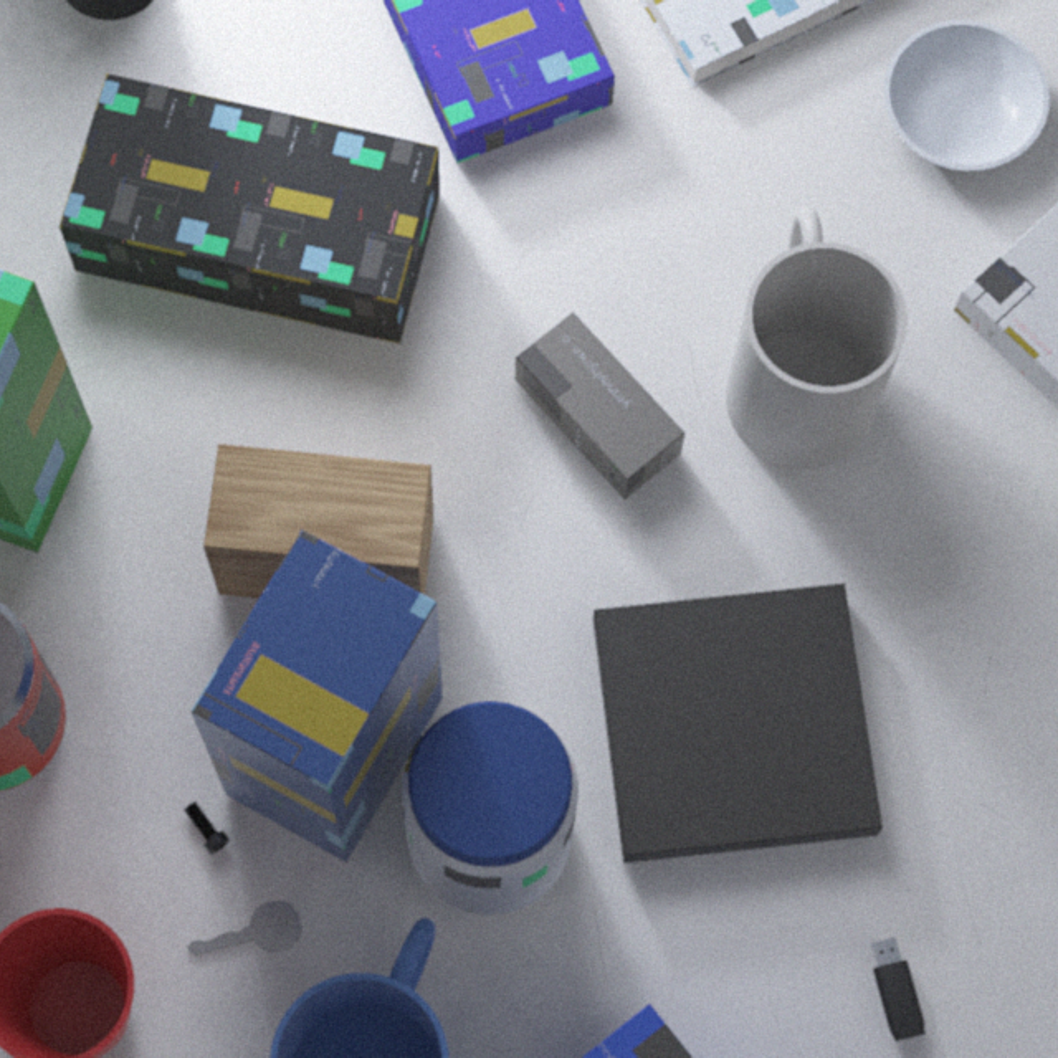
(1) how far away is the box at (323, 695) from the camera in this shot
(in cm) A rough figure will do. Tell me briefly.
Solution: Approximately 119cm.
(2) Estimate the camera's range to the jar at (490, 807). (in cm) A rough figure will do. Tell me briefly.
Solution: About 123cm from the camera.
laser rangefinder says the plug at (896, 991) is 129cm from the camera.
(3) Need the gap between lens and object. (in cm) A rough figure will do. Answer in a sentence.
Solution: The depth is 129cm.
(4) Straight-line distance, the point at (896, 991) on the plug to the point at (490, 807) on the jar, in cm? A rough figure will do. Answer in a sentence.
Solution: It comes to 23cm.
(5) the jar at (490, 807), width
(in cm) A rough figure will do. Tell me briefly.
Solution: 8cm
